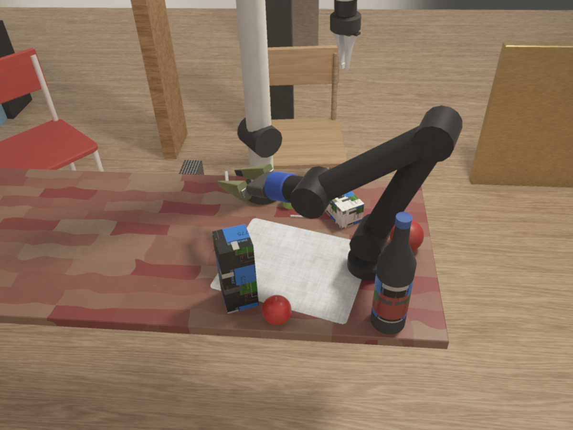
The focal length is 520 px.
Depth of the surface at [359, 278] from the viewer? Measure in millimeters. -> 1243mm.
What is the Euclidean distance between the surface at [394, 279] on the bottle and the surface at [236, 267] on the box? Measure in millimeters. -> 325mm.
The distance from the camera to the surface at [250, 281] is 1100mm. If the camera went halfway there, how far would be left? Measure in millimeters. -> 550mm.
